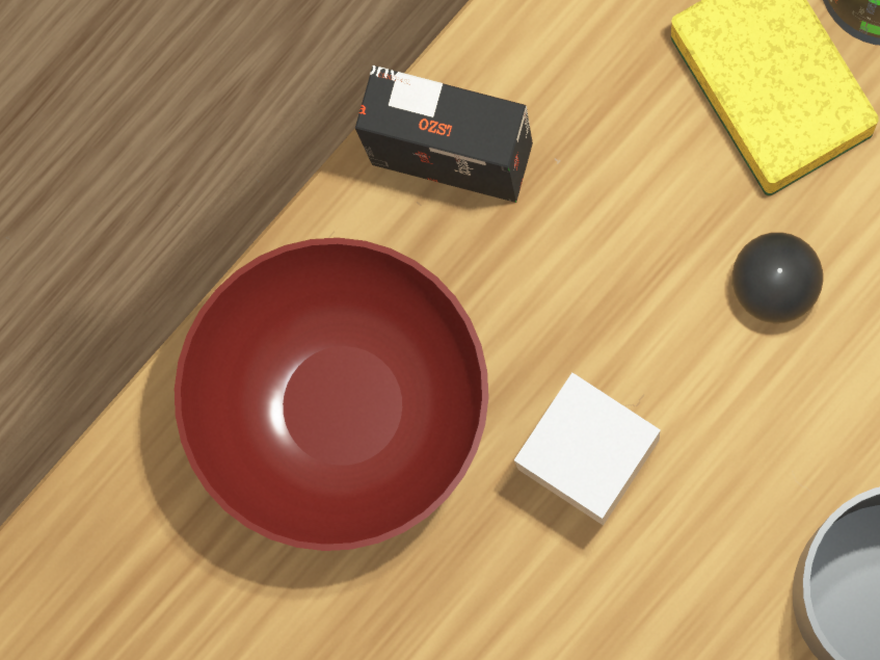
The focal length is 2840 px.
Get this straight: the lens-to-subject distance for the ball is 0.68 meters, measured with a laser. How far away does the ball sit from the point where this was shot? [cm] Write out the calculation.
Distance from the camera = 68.0 cm (as stated)
Answer: 68.0 cm
